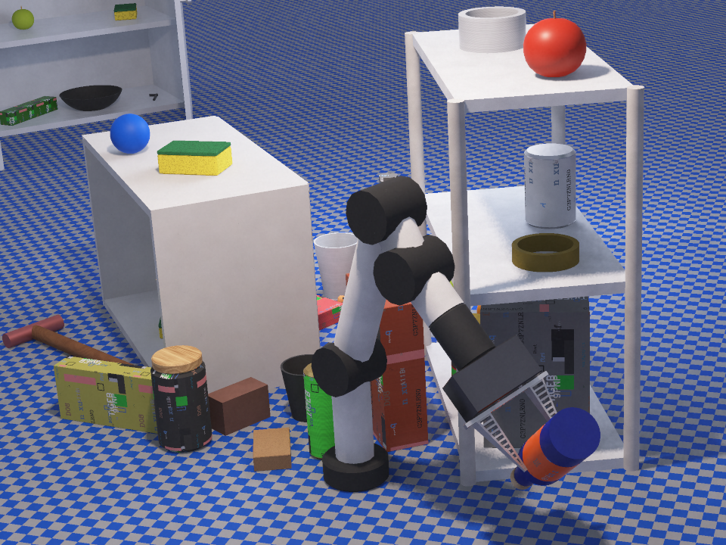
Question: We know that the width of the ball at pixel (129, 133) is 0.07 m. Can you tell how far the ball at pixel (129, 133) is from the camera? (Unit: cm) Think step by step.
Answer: Actual span = 7.0 cm (as stated)
Endpoints: (110, 133), (150, 133)
Span in pixels = 150 - 110 = 40 px
Focal length ≈ 1440 px
Depth = focal length * actual span / span in pixels = 1440 * 7.0 / 40 = 252.0 cm
